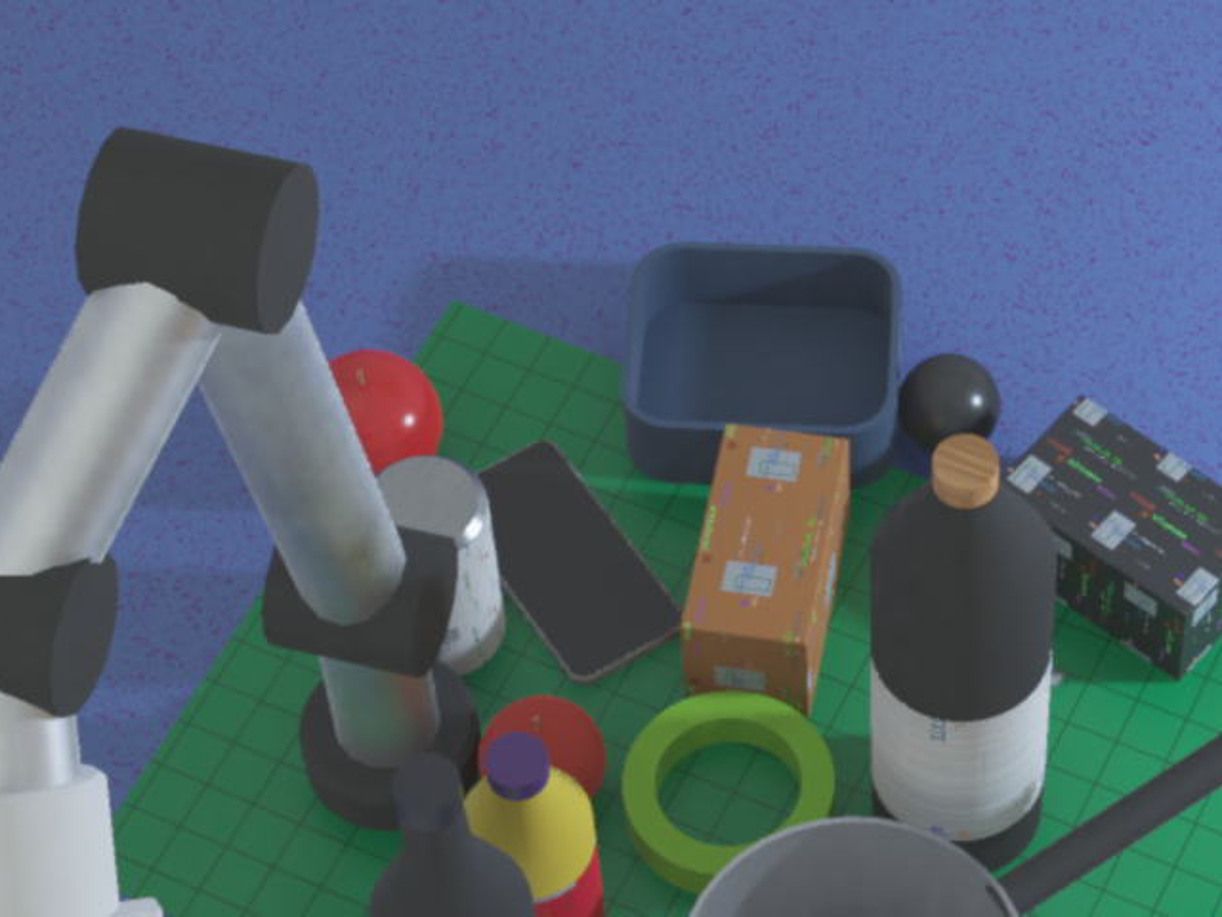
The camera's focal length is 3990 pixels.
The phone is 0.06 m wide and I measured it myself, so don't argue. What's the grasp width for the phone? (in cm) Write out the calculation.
Actual span = 6.0 cm (as stated)
There's nothing to calculate: the width is 6.0 cm.
